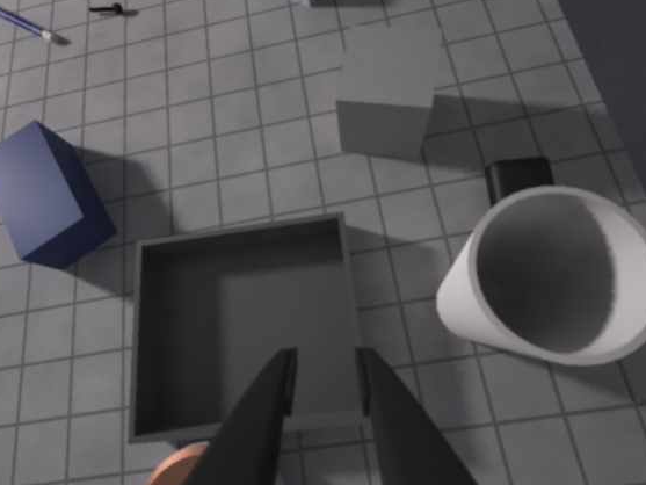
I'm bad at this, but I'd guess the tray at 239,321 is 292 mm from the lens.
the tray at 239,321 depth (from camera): 244 mm
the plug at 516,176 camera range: 236 mm
